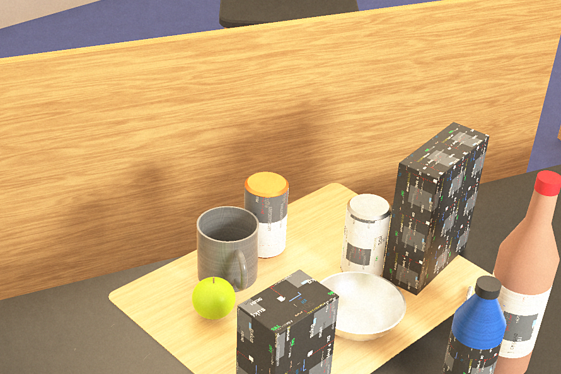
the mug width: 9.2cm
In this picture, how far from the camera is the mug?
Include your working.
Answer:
True size ≈ 9.2 cm (given)
Edges: (197, 249), (258, 249)
Apparent size = 258 - 197 = 61 px
Focal length ≈ 860 px
Depth = focal length * true size / apparent size = 860 * 9.2 / 61 = 129.7 cm
